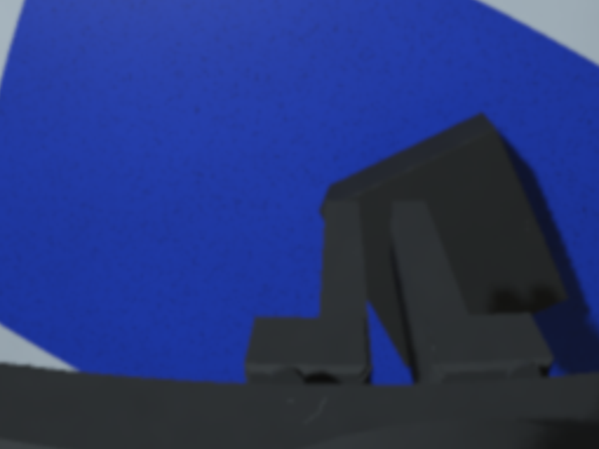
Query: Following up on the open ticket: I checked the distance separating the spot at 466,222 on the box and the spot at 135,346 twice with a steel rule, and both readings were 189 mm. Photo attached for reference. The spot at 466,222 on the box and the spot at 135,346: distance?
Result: You said it's 189 mm.
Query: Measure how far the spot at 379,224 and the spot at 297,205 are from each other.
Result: I get 54 mm.
